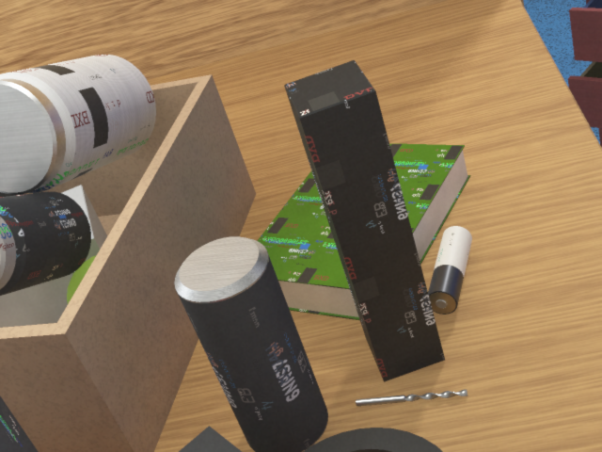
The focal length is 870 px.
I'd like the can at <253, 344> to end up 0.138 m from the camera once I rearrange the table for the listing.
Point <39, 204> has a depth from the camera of 0.59 m.
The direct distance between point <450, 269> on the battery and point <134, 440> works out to 0.233 m.
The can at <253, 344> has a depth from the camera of 0.468 m.
